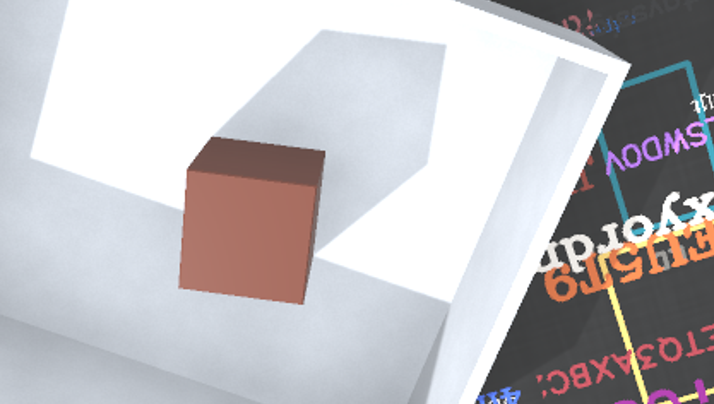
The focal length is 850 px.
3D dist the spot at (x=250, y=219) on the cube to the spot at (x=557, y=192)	9 centimetres.
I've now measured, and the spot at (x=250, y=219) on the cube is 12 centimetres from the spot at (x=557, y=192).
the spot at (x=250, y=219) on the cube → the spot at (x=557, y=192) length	12 centimetres.
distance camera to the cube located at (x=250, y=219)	34 centimetres.
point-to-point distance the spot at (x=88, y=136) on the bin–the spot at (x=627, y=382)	28 centimetres.
